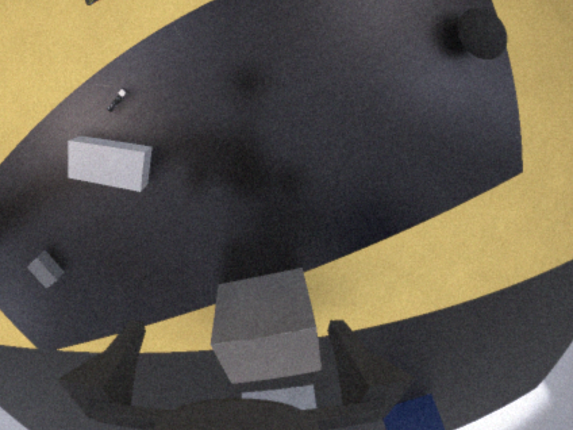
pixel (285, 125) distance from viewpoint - 20.6 cm.
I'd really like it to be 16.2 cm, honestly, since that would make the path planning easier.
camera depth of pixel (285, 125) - 20.6 cm.
